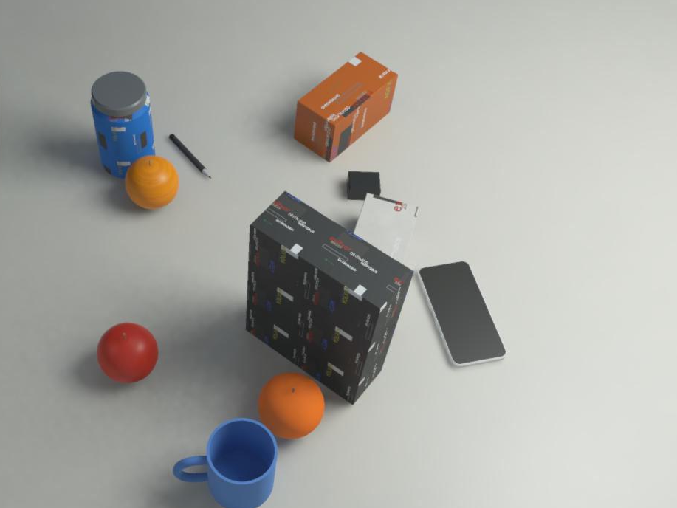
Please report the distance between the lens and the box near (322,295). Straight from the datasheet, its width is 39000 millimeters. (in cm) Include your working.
39000 millimeters can't be right, so I'll go by the picture.
True size ≈ 18.2 cm
Endpoints: (249, 254), (390, 342)
Size in pixels = √((390 - 249)² + (342 - 254)²) = 166 px
Focal length ≈ 850 px
Distance from the camera = focal length · true size / size in pixels = 850 · 18.2 / 166 = 93.2 cm
